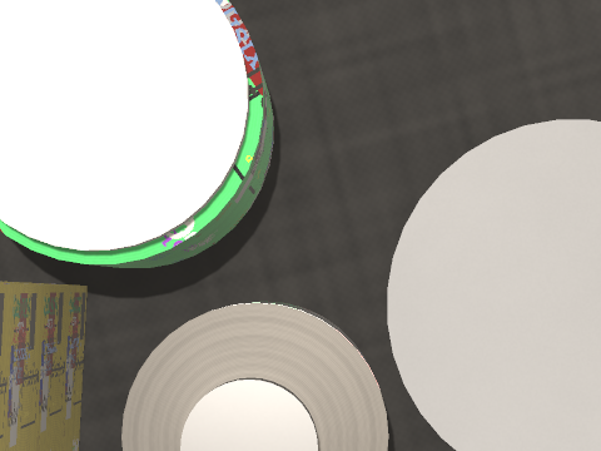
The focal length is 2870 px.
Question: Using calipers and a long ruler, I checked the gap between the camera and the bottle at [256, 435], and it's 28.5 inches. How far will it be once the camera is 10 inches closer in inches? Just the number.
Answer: 18.5

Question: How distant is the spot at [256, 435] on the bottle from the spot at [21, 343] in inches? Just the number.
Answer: 2.5

